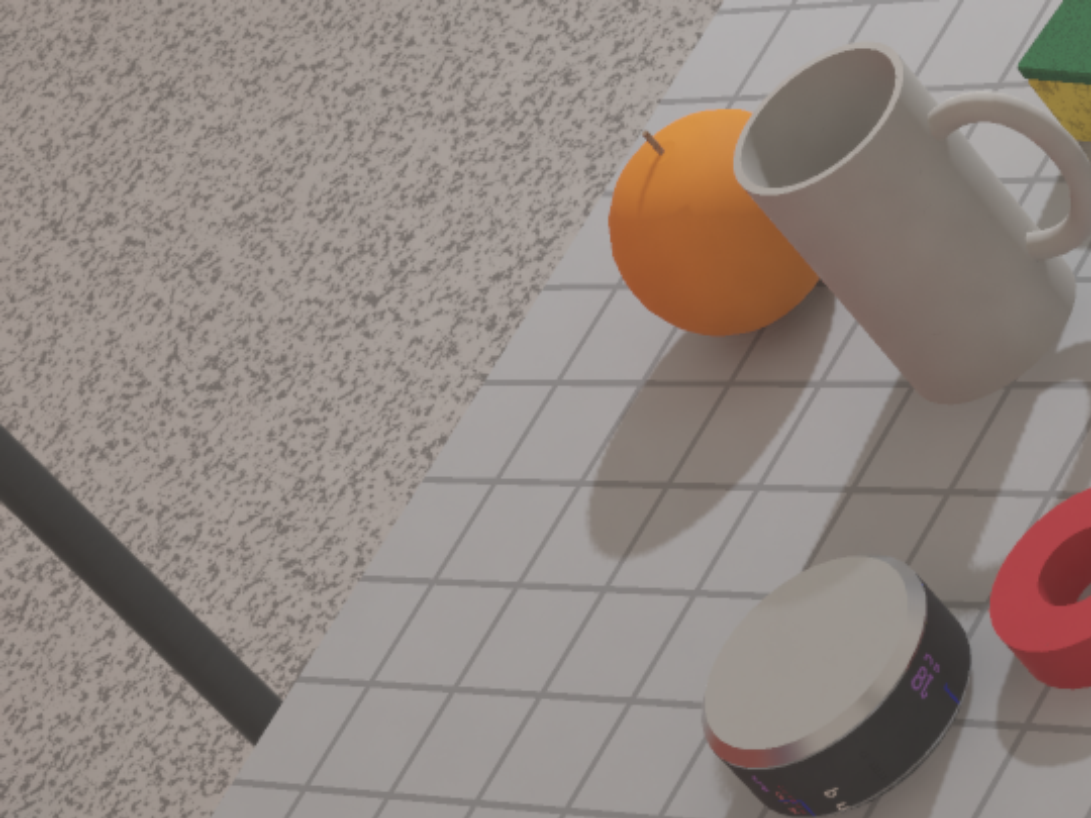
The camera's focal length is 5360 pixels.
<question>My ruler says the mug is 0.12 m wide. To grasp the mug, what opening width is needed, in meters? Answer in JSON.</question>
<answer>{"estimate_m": 0.12}</answer>
